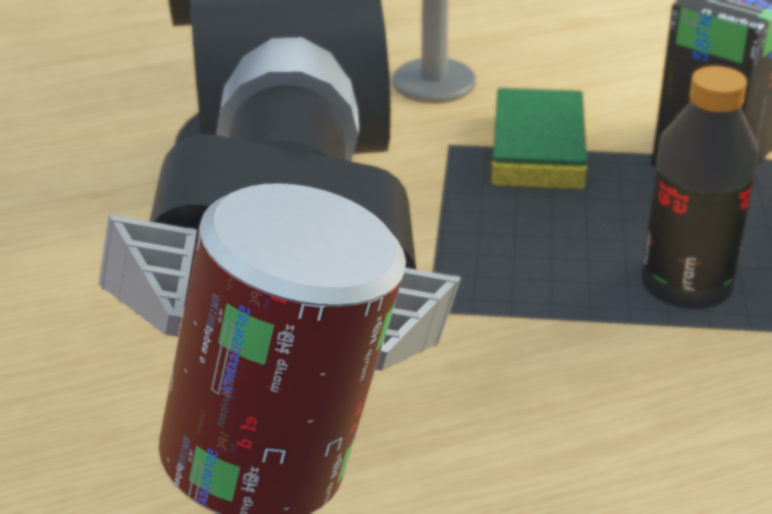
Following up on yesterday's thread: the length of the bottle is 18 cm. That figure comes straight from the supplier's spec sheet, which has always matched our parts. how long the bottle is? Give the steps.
True span ~ 18.0 cm, as given
There's nothing to calculate: the length is 18.0 cm.
